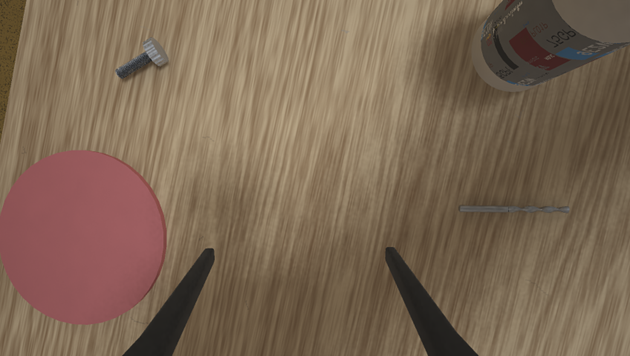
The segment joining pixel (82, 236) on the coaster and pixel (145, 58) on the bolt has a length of 105 mm.
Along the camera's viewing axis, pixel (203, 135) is 215 mm out.
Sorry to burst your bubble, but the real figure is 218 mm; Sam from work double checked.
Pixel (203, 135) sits 218 mm from the camera.
